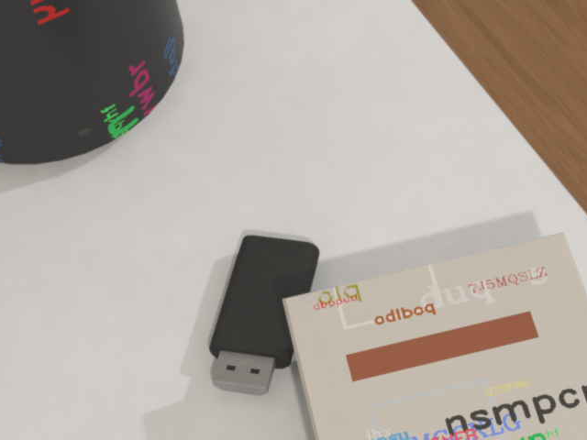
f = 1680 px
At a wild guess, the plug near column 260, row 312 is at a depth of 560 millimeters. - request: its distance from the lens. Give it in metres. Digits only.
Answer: 0.422
